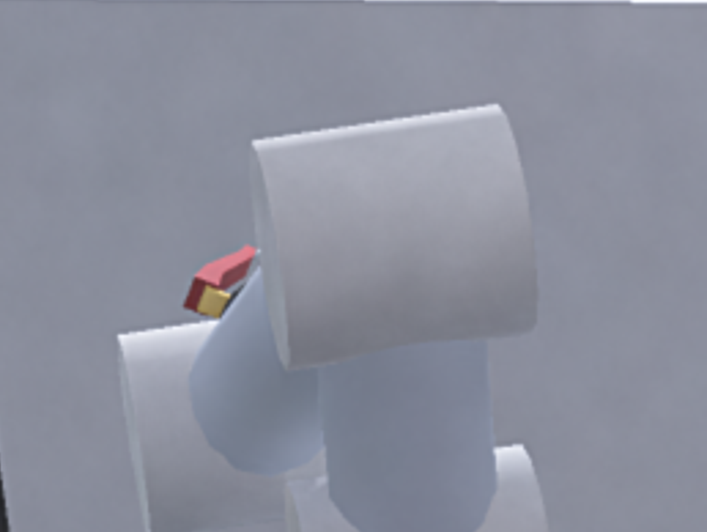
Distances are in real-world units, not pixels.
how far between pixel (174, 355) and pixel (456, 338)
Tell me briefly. The straight-line distance between pixel (174, 355) and pixel (456, 338) is 0.8 feet.
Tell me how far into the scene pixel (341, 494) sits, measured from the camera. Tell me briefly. The z-distance from the camera to pixel (341, 494) is 6.7 feet.
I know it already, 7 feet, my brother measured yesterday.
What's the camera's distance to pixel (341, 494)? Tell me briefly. The camera is separated from pixel (341, 494) by 7 feet.
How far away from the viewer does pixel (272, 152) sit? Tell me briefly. The camera sees pixel (272, 152) at a depth of 6.7 feet.
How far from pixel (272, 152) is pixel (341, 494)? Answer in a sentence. Measured point to point, pixel (341, 494) and pixel (272, 152) are 0.6 feet apart.
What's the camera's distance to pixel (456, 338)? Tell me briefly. Pixel (456, 338) has a depth from the camera of 6.8 feet.
